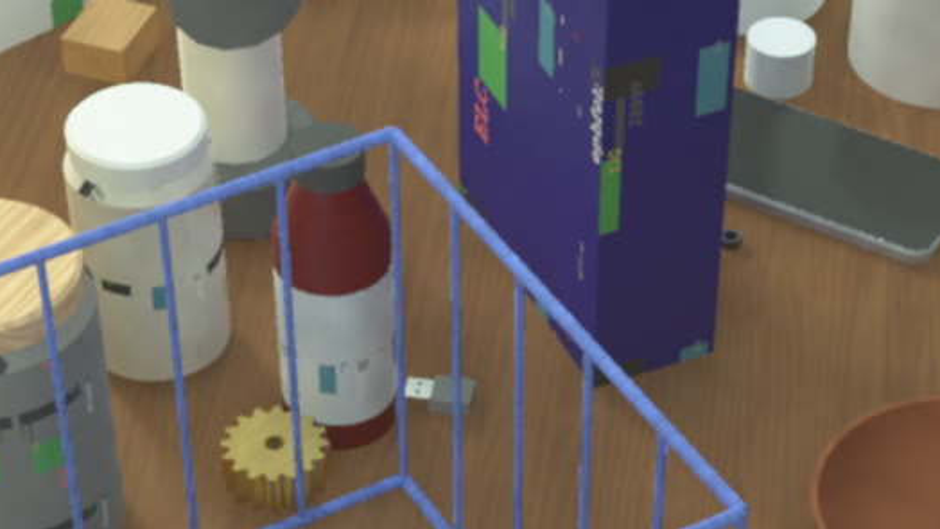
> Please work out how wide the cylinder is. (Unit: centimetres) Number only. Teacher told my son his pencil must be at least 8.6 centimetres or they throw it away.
3.1
